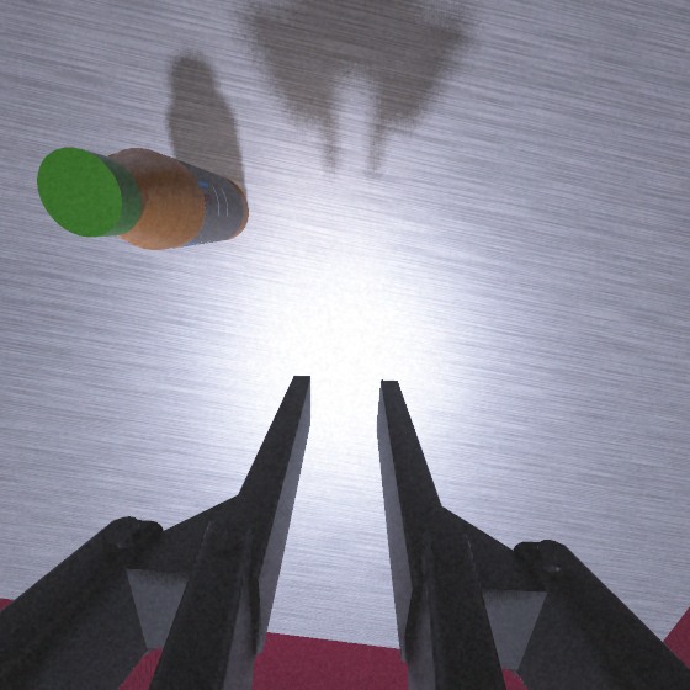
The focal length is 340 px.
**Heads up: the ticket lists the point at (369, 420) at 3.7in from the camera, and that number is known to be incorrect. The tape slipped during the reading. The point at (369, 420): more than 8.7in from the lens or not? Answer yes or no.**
Yes.

